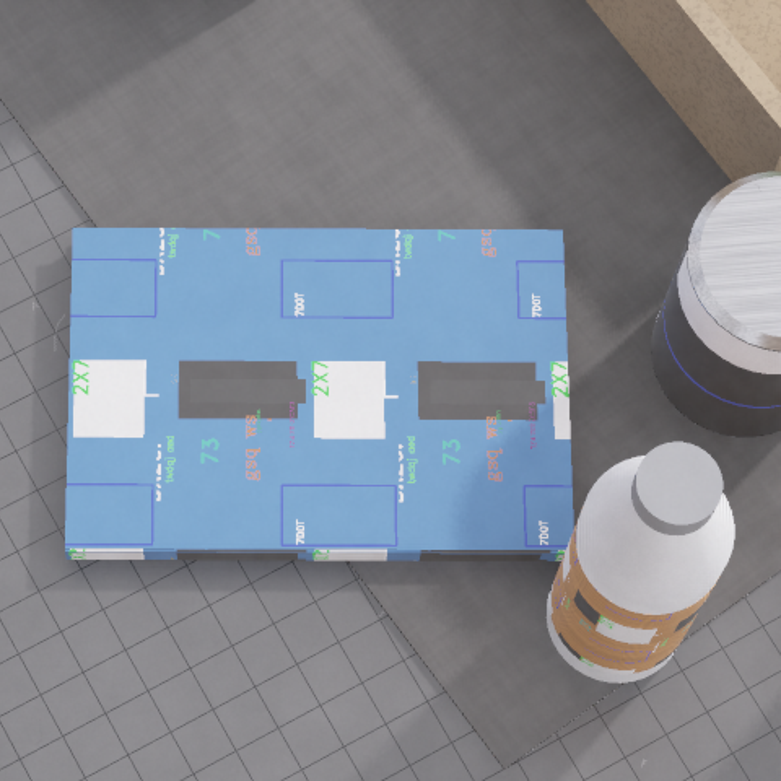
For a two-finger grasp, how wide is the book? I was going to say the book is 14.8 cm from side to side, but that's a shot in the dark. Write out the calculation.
Depth: about 116.8 cm
Edge pixels: (319, 560), (321, 230)
Apparent size = sqrt((321 - 319)^2 + (560 - 230)^2) = 330 px
Focal length: about 2860 px
Actual size = depth * apparent size / focal length = 116.8 * 330 / 2860 = 13.5 cm
